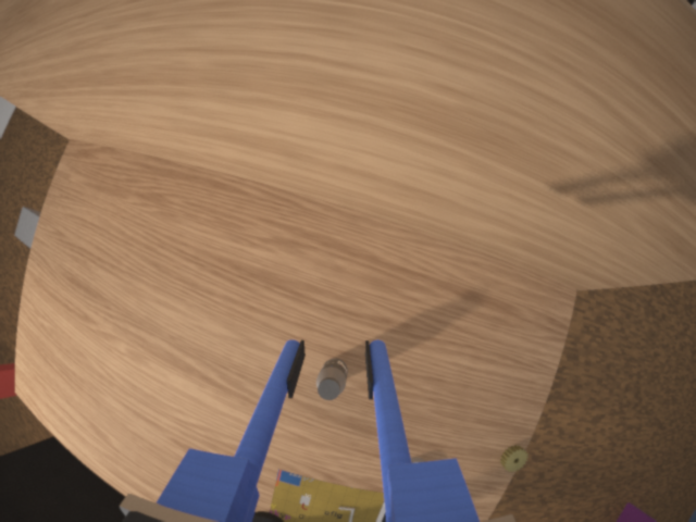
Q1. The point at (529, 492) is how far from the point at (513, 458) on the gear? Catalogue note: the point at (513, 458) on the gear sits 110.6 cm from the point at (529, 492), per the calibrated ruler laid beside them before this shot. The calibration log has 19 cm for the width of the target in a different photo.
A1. 110.6 cm

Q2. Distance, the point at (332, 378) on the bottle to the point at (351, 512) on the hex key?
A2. about 26.6 cm

